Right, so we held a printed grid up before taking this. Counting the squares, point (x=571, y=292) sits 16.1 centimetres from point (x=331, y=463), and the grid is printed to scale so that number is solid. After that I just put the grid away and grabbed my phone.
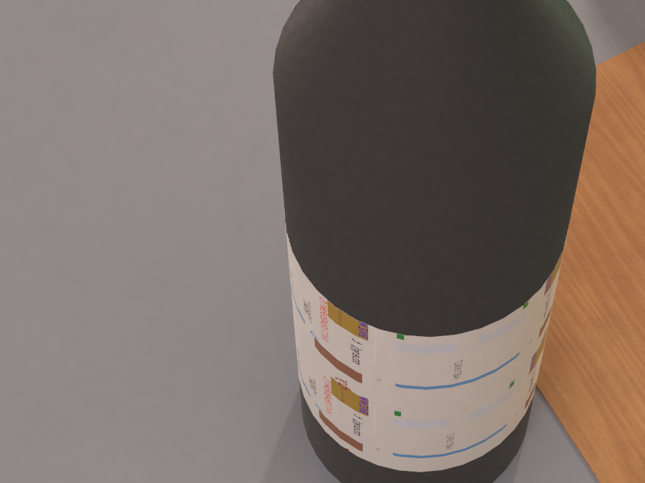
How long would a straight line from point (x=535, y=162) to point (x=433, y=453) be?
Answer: I get 24.2 centimetres.
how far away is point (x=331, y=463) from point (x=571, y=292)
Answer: Straight line: 16.1 centimetres.
